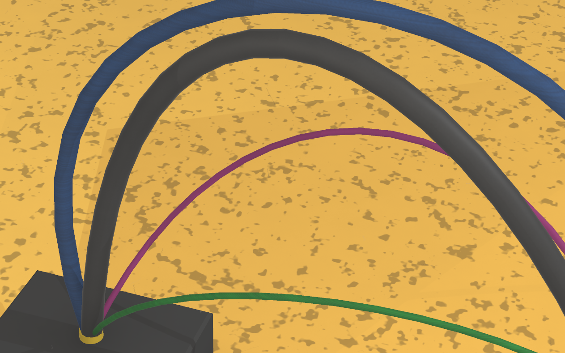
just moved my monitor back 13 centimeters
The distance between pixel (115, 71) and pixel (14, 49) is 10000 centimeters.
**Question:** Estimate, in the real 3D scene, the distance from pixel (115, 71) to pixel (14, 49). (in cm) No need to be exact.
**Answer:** That 10000 centimeters doesn't fit this picture. I'd estimate 51 centimeters.

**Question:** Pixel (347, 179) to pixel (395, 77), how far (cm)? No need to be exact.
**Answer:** About 45 centimeters

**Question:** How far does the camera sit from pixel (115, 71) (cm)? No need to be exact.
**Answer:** About 65 centimeters

